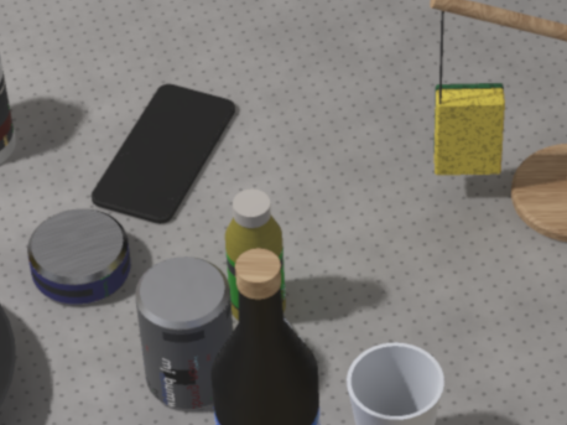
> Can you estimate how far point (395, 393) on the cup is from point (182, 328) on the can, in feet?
about 0.6 ft
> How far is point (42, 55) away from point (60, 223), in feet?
about 0.8 ft
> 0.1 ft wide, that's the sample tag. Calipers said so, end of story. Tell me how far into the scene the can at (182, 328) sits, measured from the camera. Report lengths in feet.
about 5.4 ft
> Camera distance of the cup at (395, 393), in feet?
about 5.5 ft
